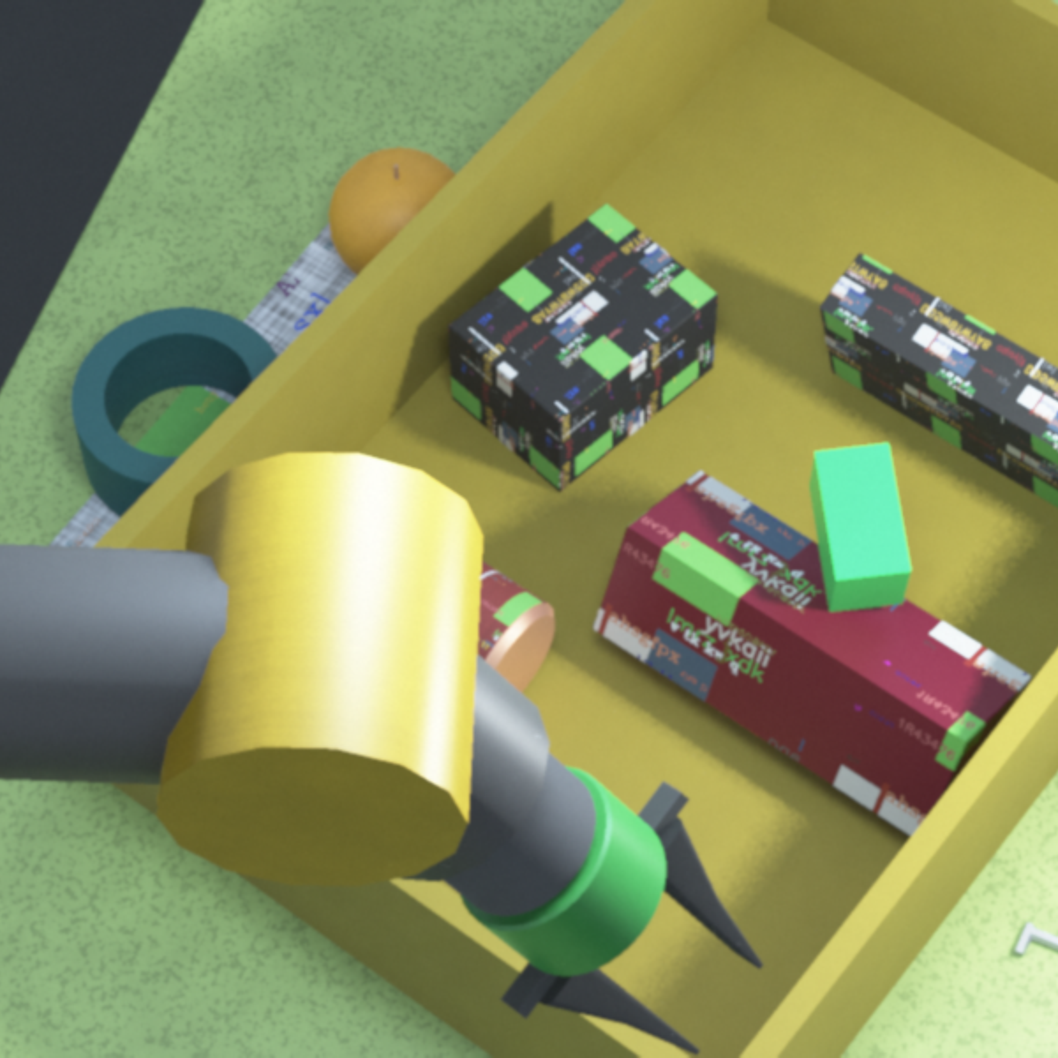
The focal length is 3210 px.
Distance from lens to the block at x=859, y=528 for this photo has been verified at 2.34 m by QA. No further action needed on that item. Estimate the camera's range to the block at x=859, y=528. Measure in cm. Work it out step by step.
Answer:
Distance ≈ 234.0 cm (as stated)
Answer: 234.0 cm
